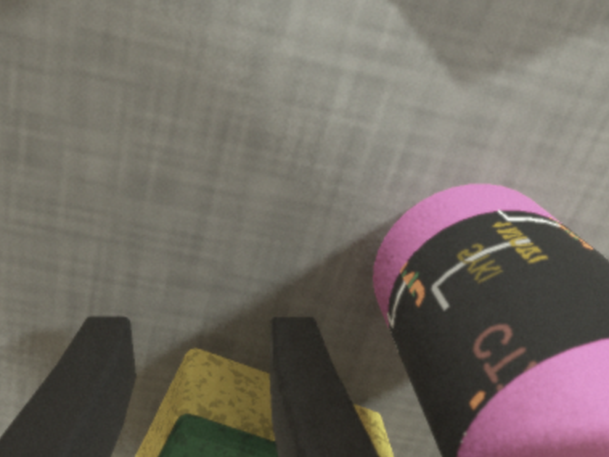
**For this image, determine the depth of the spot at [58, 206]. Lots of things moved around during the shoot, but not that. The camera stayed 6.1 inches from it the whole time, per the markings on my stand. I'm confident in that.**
6.1 inches

